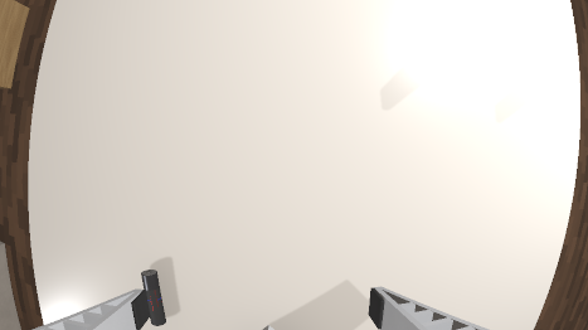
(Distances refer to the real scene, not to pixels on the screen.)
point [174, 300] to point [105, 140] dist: 15 centimeters.
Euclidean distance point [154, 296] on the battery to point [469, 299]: 29.3 centimeters.
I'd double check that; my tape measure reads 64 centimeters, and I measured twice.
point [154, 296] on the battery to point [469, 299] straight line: 64 centimeters.
